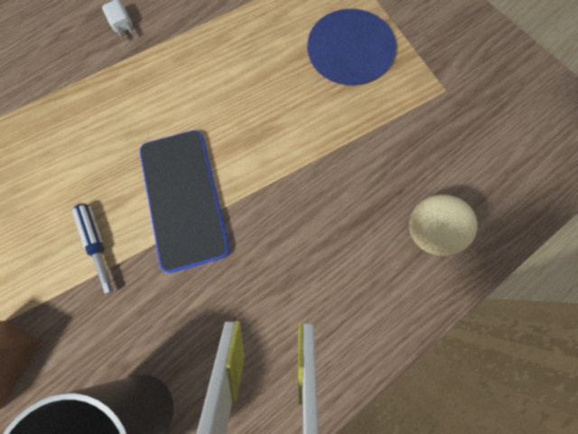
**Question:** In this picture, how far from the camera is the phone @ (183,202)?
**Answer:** About 12.4 inches.

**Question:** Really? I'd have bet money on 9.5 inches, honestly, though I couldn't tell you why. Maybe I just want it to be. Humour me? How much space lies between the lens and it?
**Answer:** Close to 12.4 inches.

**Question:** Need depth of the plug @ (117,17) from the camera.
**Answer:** Around 14.2 inches.

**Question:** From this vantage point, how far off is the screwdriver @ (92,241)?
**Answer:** It's 11.8 inches away.

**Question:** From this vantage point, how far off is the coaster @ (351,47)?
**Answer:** Its depth is about 14.1 inches.

